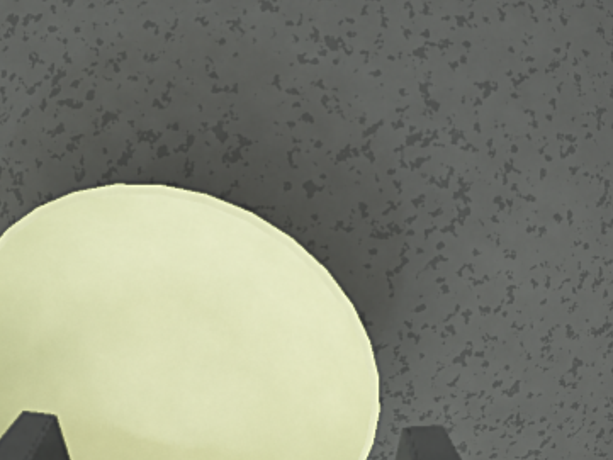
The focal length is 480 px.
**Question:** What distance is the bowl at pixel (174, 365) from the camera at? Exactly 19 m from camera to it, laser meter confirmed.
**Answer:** About 19.4 centimeters, going by the photo. Is 19 m a typo?

